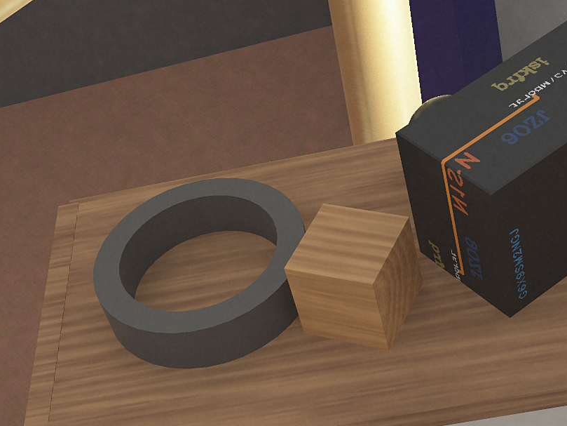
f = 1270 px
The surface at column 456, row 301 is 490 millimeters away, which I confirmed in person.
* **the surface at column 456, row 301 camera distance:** 490 millimeters
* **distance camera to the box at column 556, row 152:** 446 millimeters
